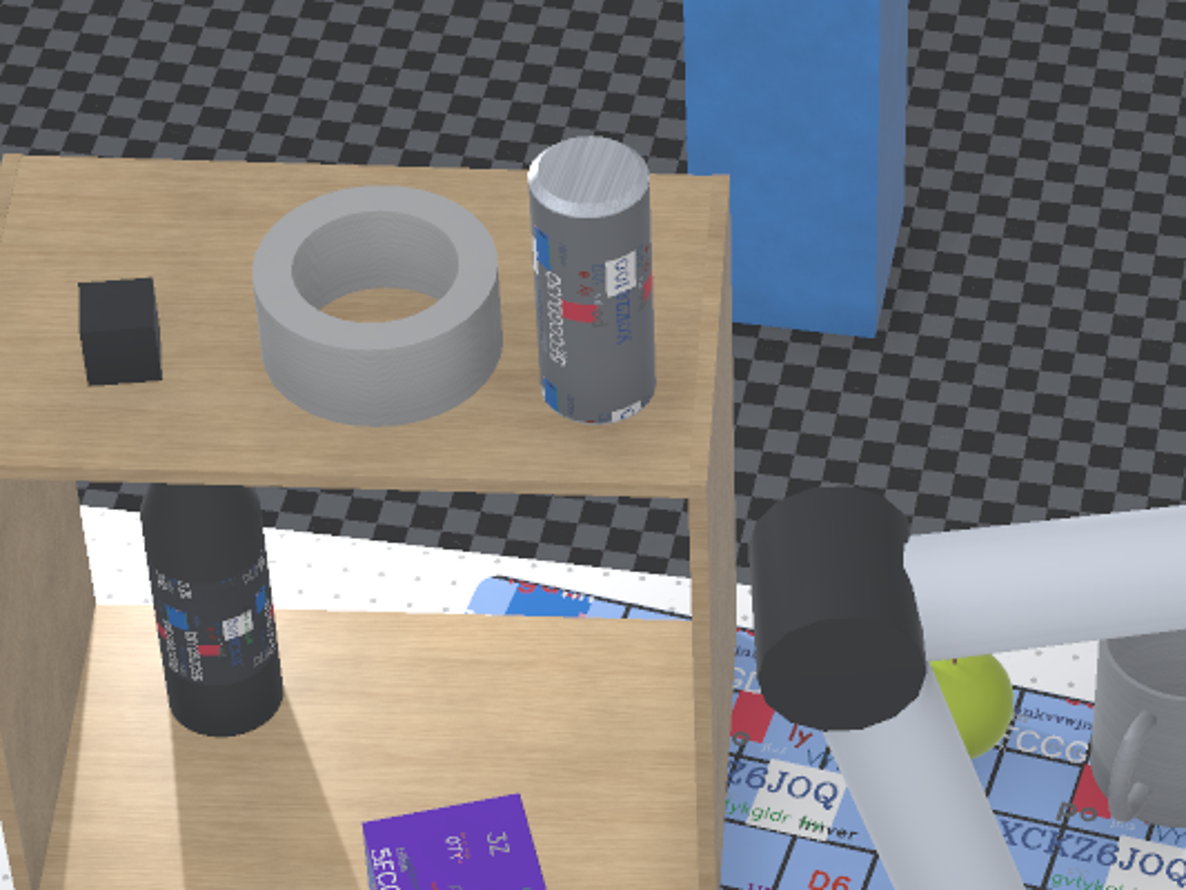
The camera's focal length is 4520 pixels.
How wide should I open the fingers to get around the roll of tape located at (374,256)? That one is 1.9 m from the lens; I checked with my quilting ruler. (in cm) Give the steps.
Distance from the camera = 190.0 cm, as given
Endpoints: (258, 317), (500, 295)
Apparent size = √((500 − 258)² + (317 − 295)²) = 243 px
Actual size = distance from the camera × apparent size ÷ focal length = 190.0 × 243 ÷ 4520 = 10.2 cm
